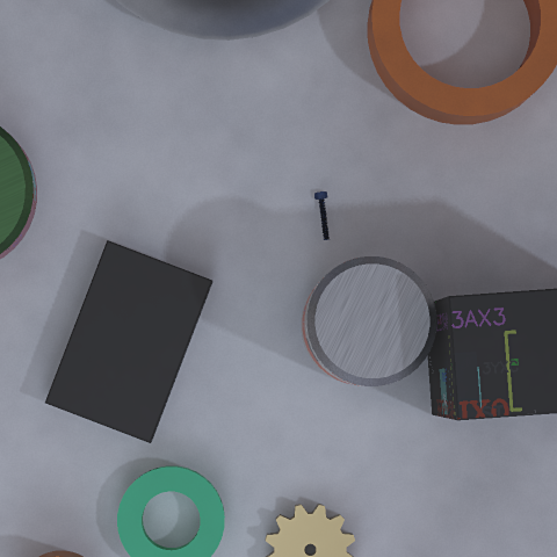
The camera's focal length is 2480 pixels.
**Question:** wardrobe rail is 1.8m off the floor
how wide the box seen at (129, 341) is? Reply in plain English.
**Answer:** 0.06m or so.

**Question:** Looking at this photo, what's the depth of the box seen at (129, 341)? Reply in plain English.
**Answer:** 1.35m.

